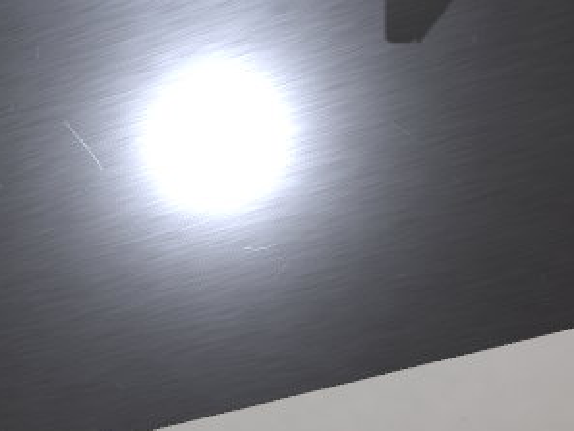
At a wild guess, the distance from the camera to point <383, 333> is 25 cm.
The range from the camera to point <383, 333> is 27.6 cm.
